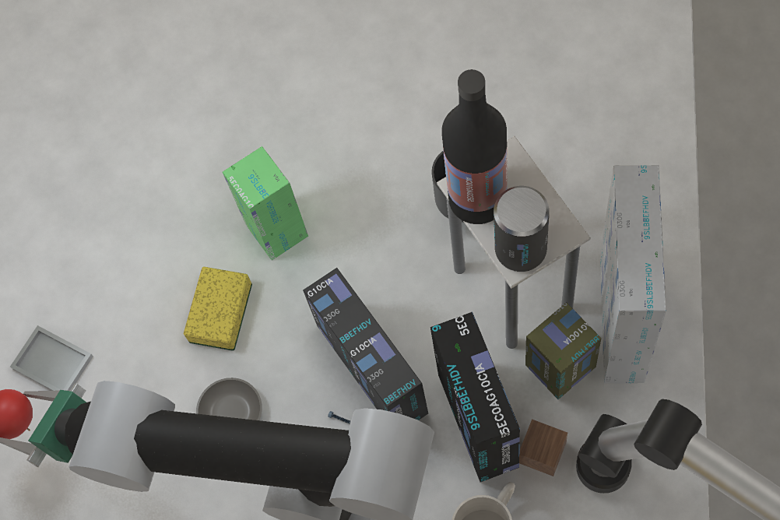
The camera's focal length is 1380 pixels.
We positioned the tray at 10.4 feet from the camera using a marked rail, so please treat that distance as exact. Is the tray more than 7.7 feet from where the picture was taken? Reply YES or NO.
YES.
